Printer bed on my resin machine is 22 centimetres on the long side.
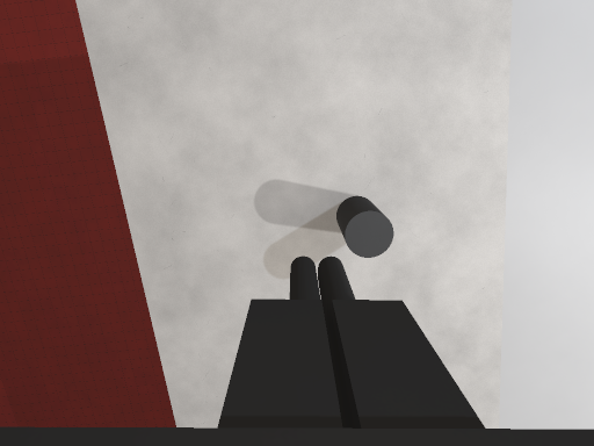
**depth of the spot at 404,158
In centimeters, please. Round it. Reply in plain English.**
It's about 29 centimetres away.

